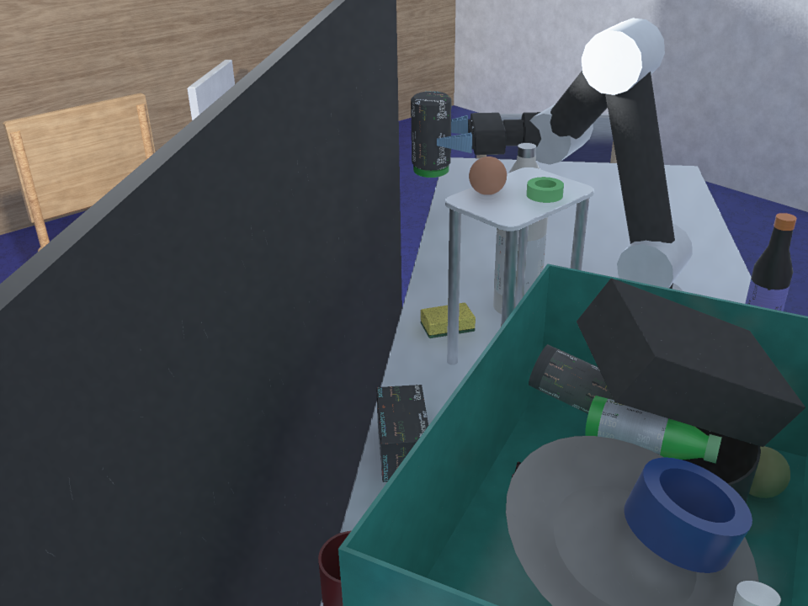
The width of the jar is 7.5 cm.
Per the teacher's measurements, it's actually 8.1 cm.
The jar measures 8.1 cm across.
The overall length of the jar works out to 17.7 cm.
